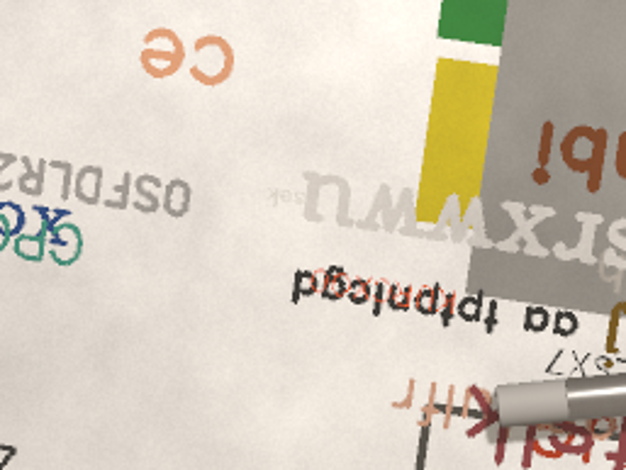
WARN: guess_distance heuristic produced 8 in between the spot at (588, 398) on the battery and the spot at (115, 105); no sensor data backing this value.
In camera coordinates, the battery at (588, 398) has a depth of 9 in.
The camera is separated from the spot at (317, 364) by 10 in.
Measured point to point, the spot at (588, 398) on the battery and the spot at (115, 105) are 6 in apart.
